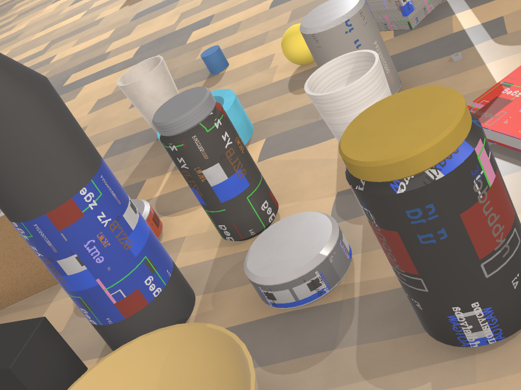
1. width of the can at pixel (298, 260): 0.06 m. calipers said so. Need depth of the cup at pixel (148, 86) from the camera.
0.71 m.
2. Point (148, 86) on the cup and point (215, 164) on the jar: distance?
0.24 m.
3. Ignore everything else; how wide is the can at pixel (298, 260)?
0.06 m.
